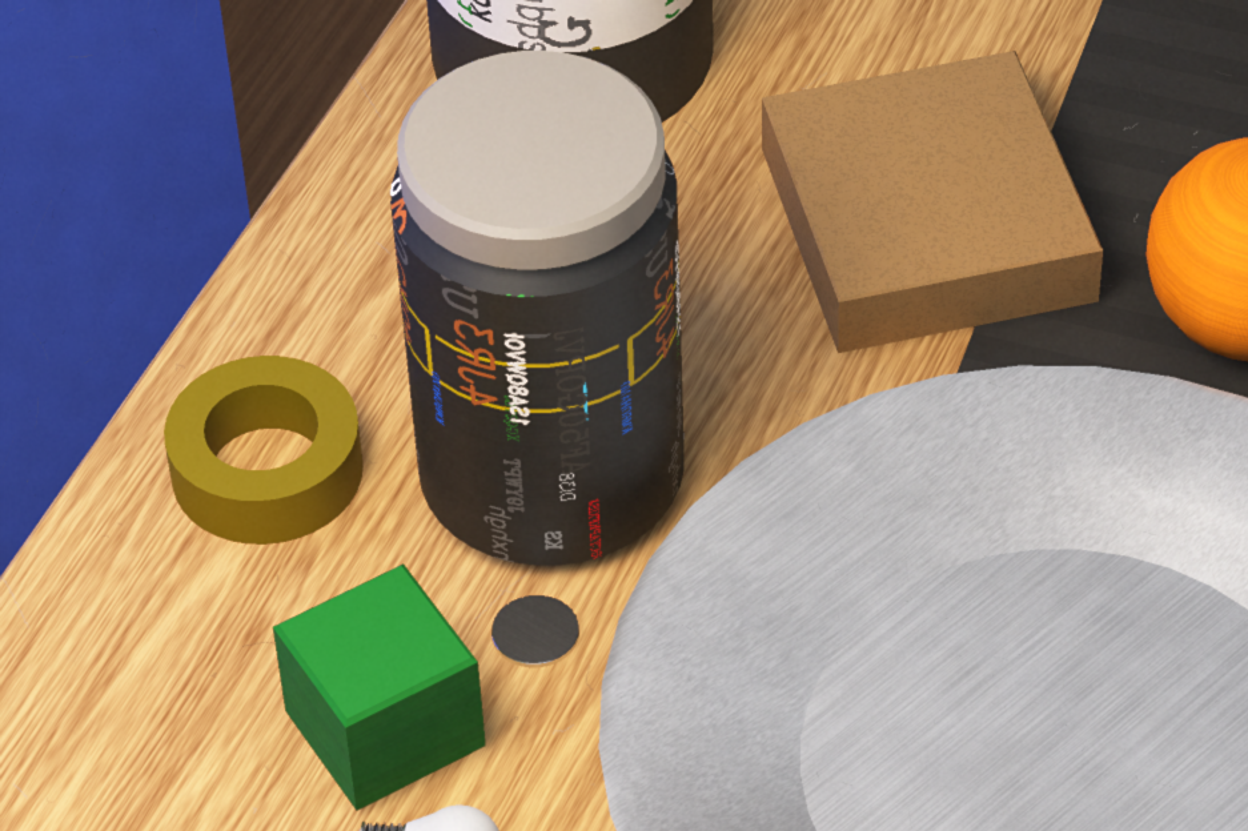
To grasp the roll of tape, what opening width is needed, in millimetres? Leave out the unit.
53
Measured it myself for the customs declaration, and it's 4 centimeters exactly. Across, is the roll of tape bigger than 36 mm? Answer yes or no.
yes
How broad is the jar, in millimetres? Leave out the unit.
55
